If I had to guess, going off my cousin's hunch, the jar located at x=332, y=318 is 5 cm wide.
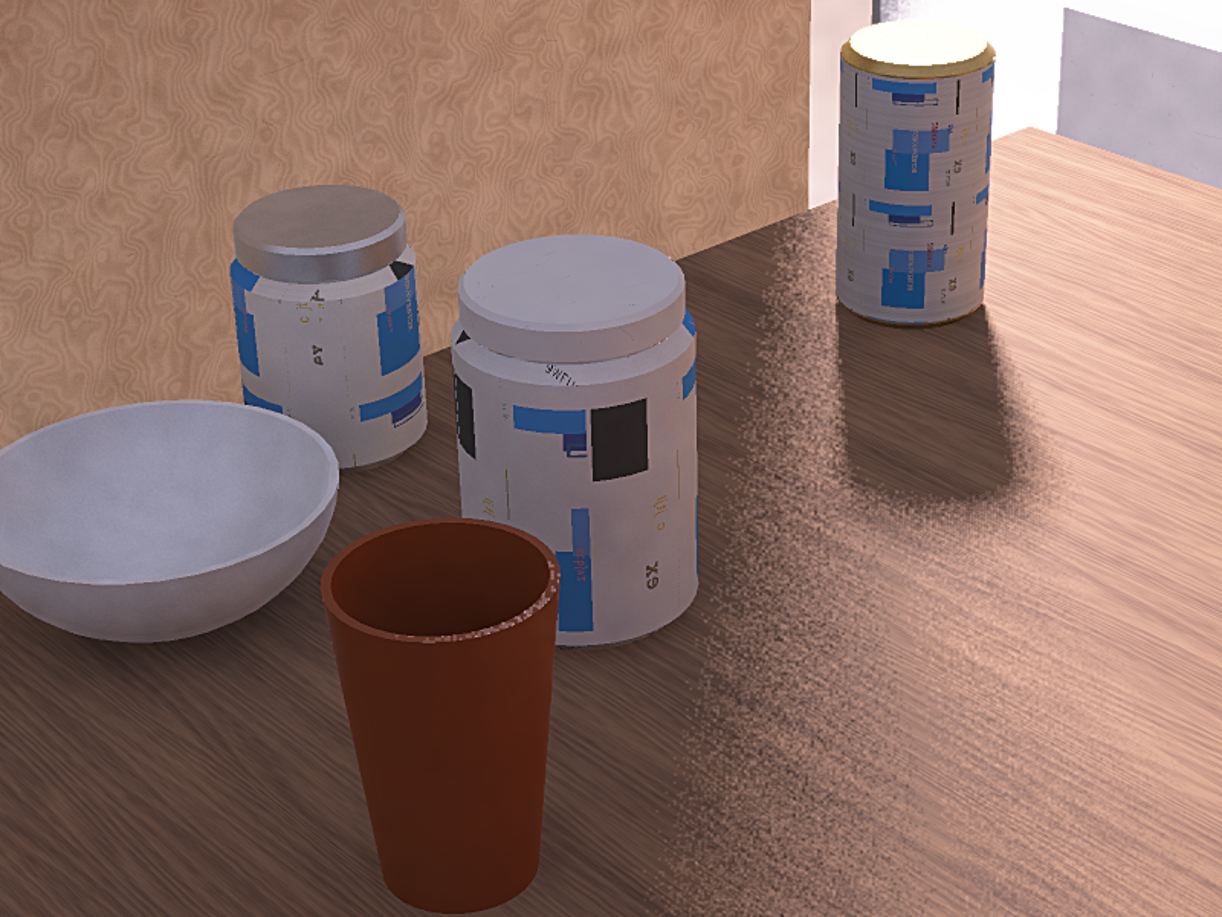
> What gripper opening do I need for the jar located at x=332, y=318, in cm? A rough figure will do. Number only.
7
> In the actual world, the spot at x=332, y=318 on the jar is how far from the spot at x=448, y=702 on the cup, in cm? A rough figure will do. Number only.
29
